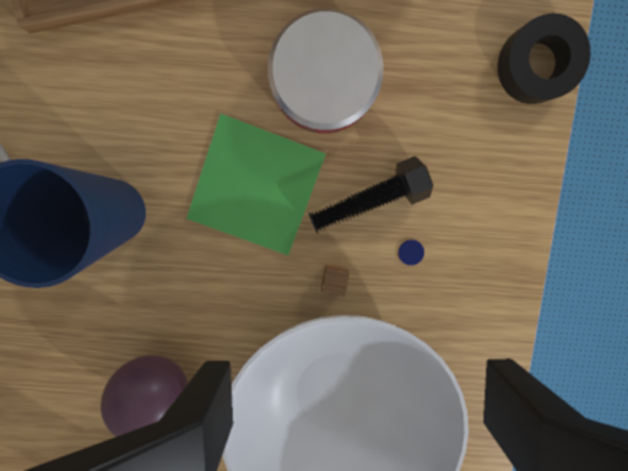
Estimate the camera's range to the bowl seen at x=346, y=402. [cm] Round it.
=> 35
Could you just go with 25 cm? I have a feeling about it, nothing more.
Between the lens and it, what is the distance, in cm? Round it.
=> 35
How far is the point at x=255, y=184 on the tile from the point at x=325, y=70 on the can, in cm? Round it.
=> 11
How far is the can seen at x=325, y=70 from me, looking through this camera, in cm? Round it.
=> 27
